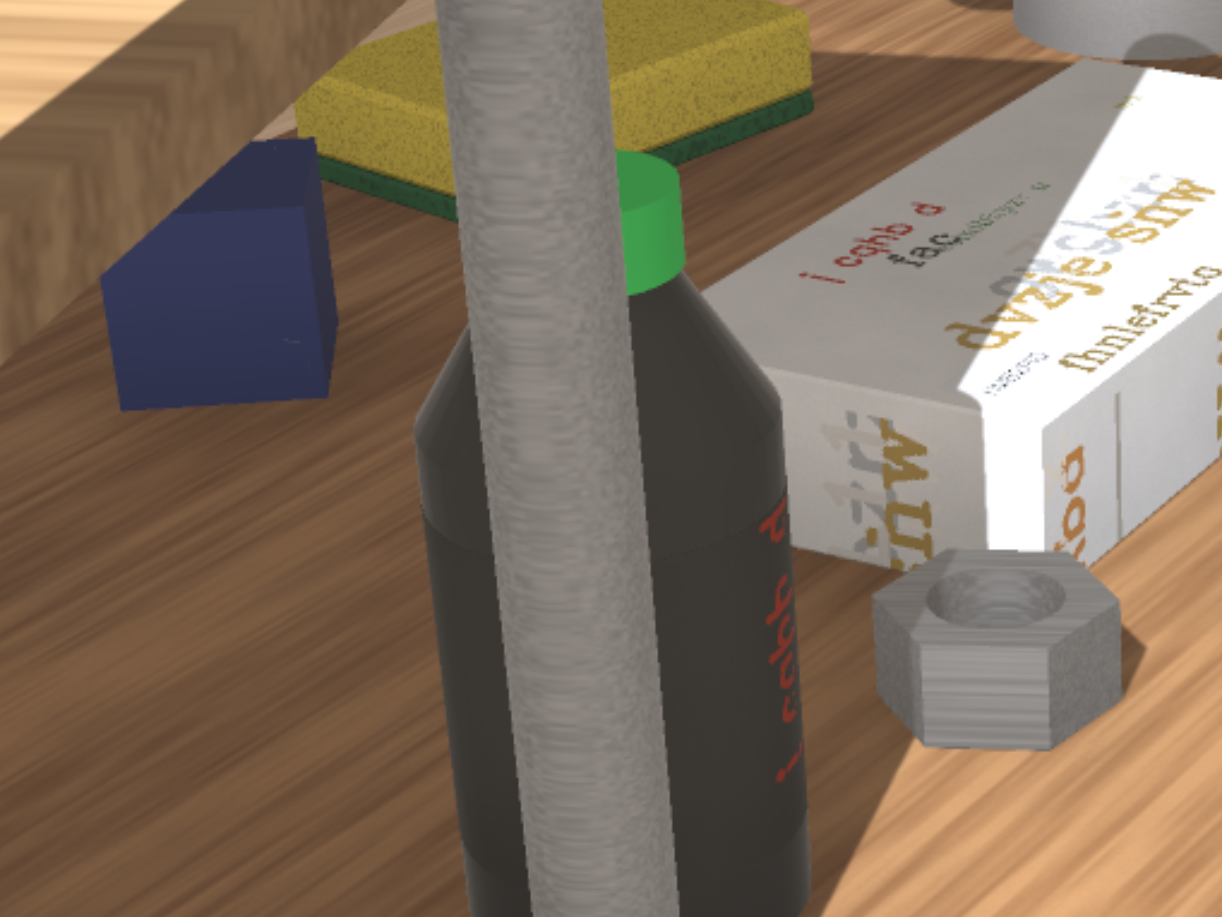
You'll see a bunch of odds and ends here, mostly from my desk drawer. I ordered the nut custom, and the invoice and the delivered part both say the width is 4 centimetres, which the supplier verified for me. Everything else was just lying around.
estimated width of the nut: 4 centimetres
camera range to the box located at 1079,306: 66 centimetres
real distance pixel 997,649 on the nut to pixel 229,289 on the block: 21 centimetres
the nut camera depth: 58 centimetres
